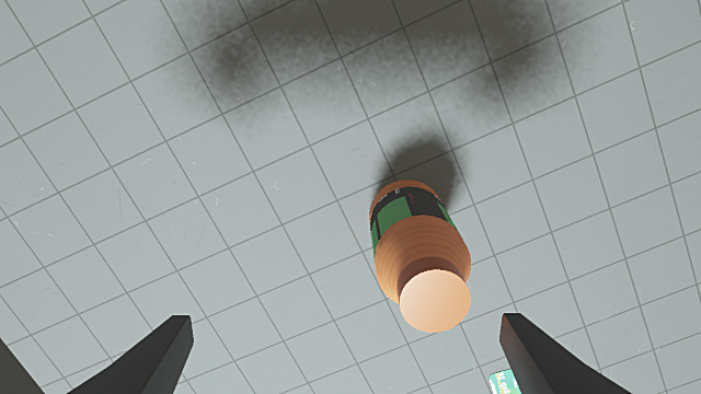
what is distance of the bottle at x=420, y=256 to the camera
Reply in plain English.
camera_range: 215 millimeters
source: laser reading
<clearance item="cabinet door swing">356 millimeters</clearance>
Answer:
The range from the camera to the bottle at x=420, y=256 is 215 millimeters.
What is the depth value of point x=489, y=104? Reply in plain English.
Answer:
Point x=489, y=104 sits 285 millimeters from the camera.
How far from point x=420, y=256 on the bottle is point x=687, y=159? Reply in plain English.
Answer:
A string stretched from point x=420, y=256 on the bottle to point x=687, y=159 would measure 199 millimeters.
